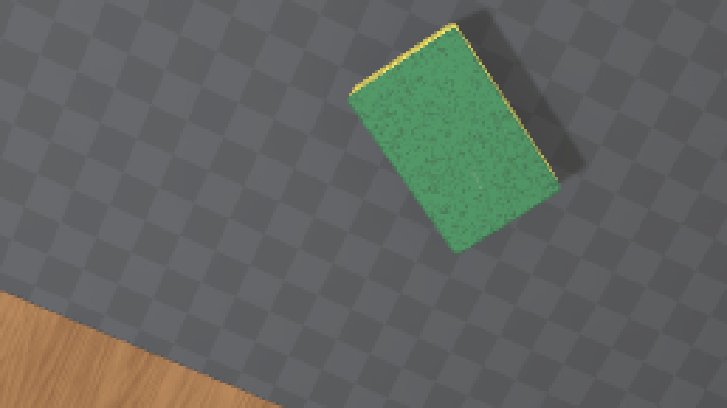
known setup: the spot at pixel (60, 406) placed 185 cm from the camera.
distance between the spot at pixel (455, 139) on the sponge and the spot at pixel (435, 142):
1 cm.
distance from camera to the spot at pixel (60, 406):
185 cm.
